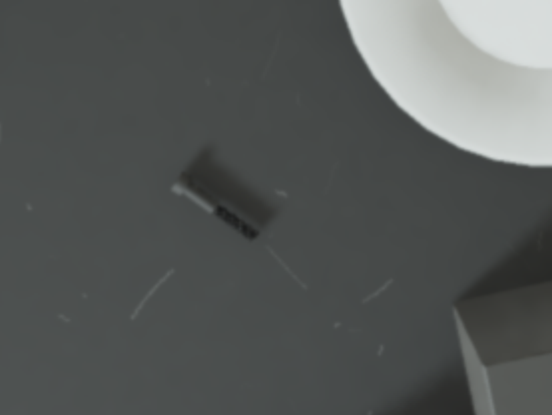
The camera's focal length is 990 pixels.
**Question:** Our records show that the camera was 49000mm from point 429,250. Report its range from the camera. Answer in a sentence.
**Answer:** I think there's been a mix-up: it looks like 407mm, not 49000mm.

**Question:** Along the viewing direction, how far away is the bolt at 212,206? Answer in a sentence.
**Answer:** The depth is 400mm.

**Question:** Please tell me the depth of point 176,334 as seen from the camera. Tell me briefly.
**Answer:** Approximately 418mm.

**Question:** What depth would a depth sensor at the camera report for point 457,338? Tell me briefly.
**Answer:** Roughly 413mm.

